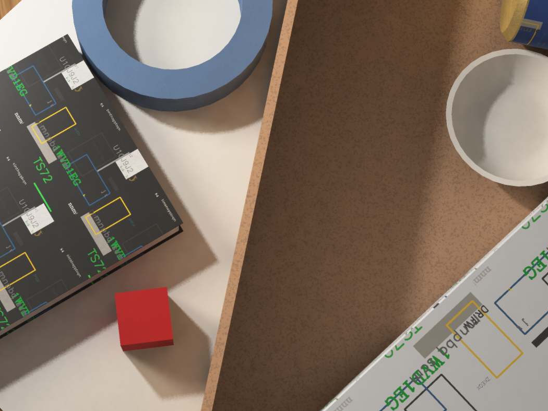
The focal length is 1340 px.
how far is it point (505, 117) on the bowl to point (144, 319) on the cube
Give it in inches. Roughly 8.9 inches.
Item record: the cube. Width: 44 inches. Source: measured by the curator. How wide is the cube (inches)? That 44 inches doesn't fit this picture. I'd estimate 1.1 inches.
